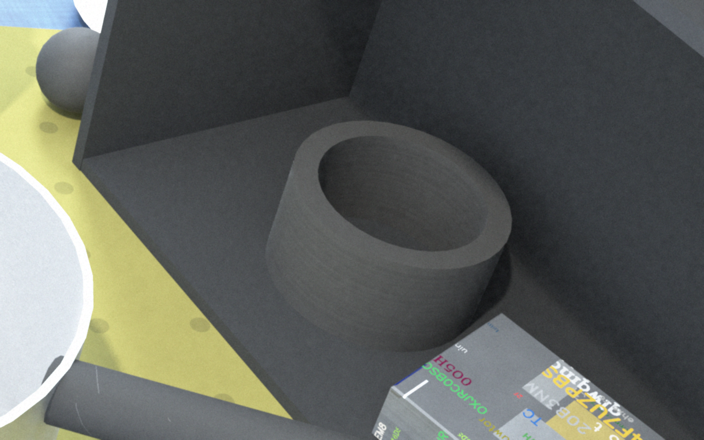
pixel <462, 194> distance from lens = 71.8cm
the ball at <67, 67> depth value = 73.1cm
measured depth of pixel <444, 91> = 76.7cm
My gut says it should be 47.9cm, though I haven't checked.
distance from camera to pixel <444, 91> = 76.7cm
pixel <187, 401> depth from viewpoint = 49.4cm
